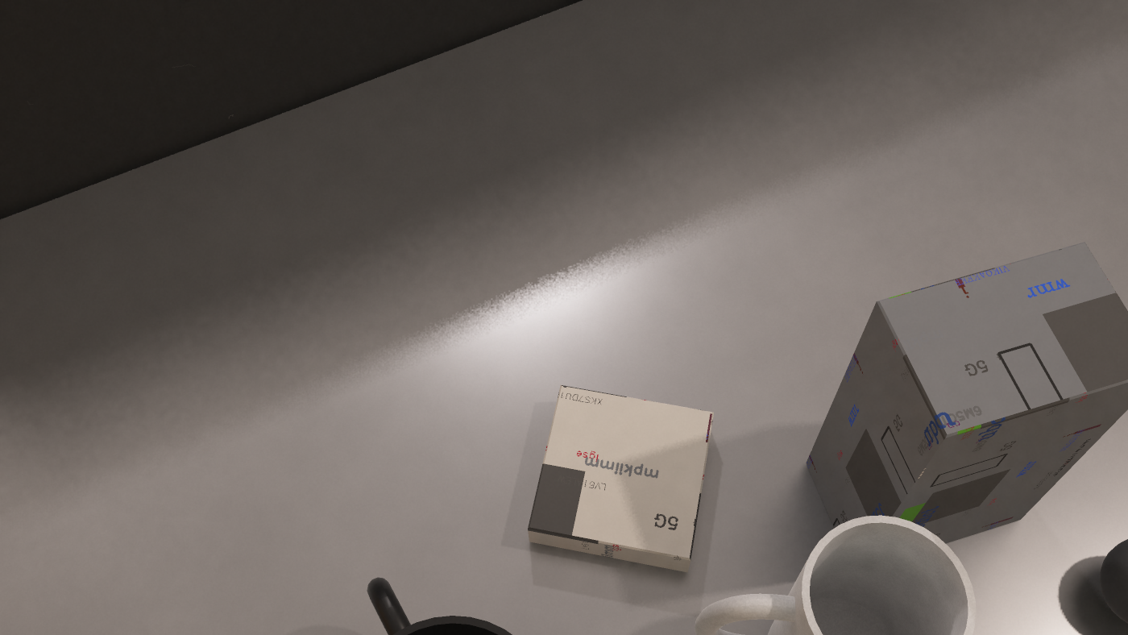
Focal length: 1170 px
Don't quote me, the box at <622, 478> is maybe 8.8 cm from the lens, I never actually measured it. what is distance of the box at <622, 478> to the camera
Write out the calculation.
Real span ≈ 7.8 cm
Endpoints: (542, 464), (701, 492)
Span in pixels = √((701 - 542)² + (492 - 464)²) = 161 px
Depth = focal length · real span / span in pixels = 1170 · 7.8 / 161 = 56.7 cm
